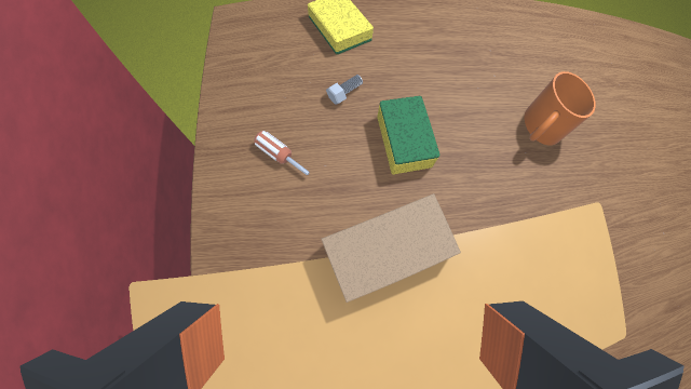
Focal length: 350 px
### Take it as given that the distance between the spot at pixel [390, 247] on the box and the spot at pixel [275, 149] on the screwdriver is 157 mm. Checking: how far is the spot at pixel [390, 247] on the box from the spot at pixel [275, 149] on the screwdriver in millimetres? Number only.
157

